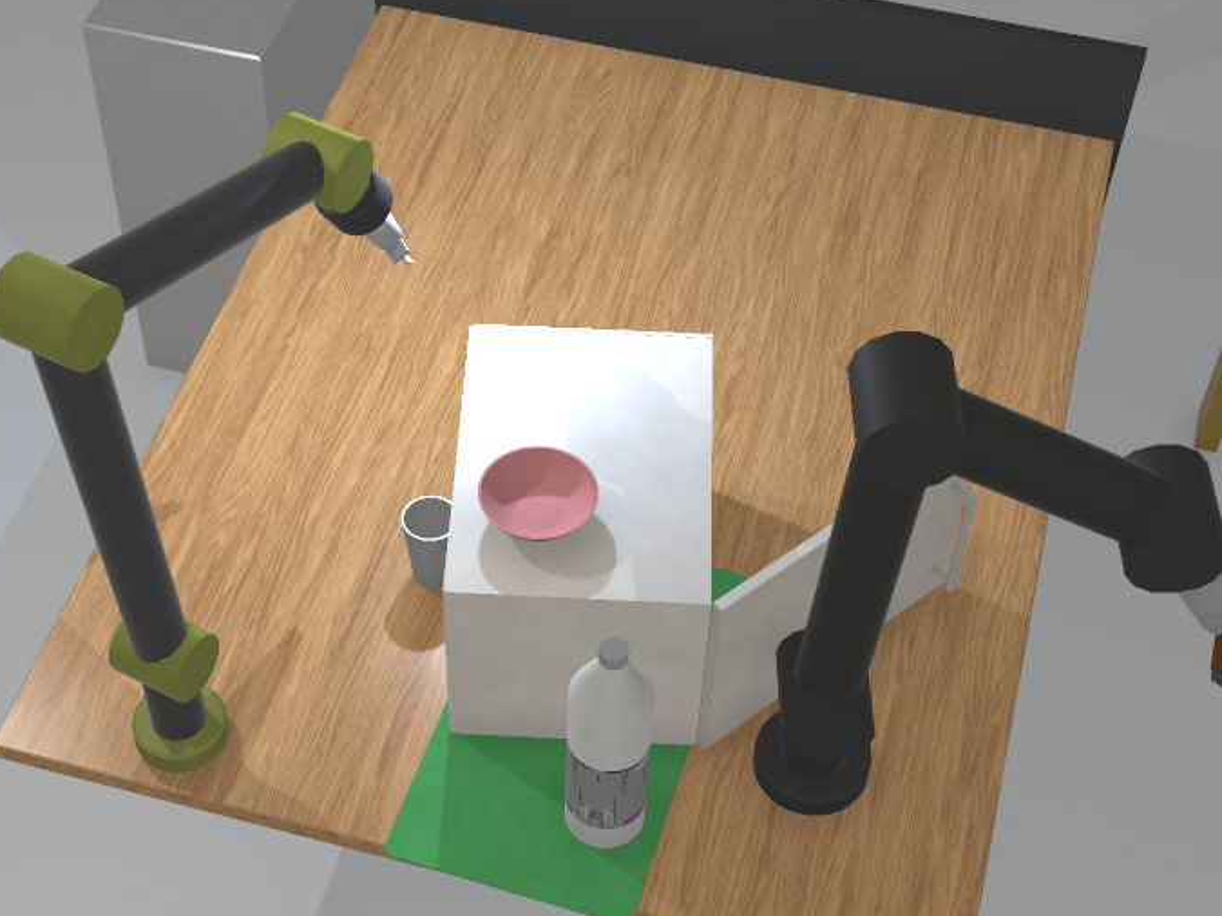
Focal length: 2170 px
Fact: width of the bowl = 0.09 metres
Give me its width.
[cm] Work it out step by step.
Physical span = 9.0 cm, as given
No estimate is needed, so the answer is 9.0 cm.
